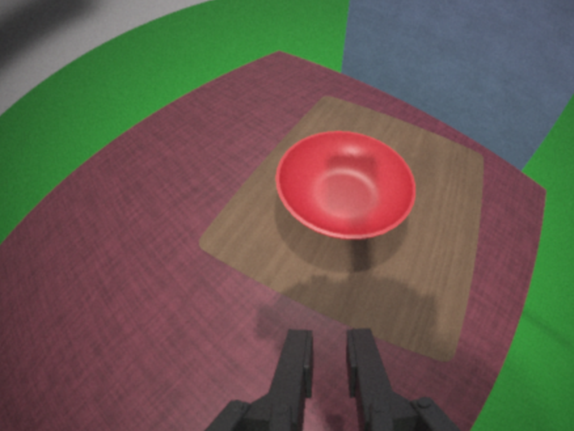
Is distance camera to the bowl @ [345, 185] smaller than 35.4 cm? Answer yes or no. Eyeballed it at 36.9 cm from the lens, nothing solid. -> Yes.
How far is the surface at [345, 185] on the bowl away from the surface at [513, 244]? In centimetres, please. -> It's about 21.8 cm.
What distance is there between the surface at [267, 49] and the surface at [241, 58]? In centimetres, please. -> Roughly 27 cm in a straight line.
